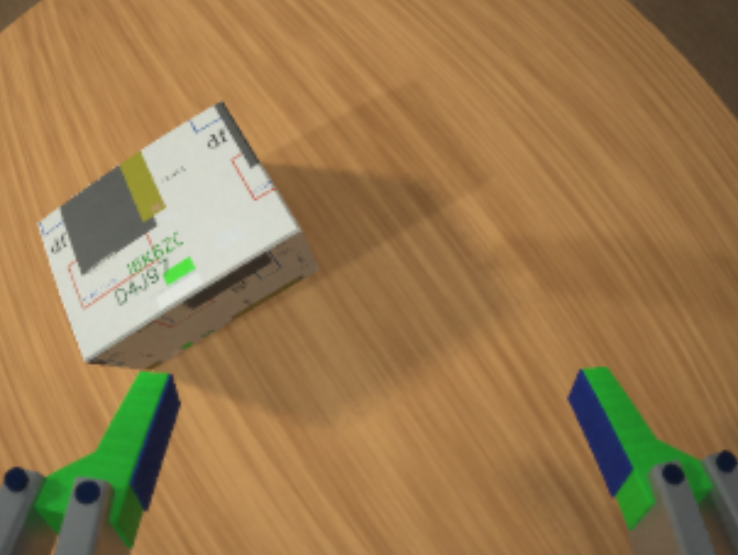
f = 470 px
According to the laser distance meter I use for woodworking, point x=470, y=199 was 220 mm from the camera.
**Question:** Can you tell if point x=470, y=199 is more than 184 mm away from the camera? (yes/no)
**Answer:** yes

